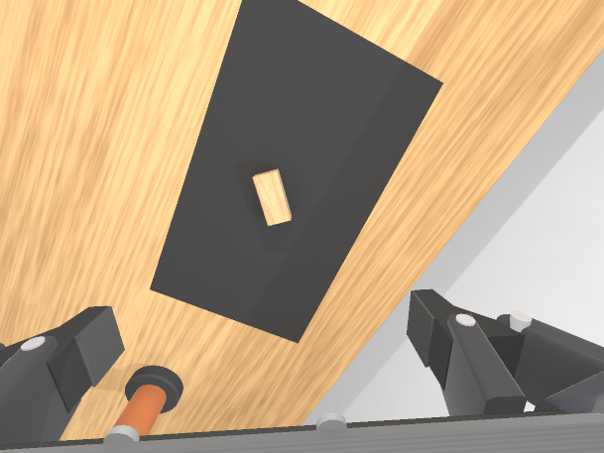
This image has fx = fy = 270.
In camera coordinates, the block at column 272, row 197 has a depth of 13.6 inches.
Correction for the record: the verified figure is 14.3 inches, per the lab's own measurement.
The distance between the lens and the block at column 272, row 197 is 14.3 inches.
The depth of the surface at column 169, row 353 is 18.8 inches.
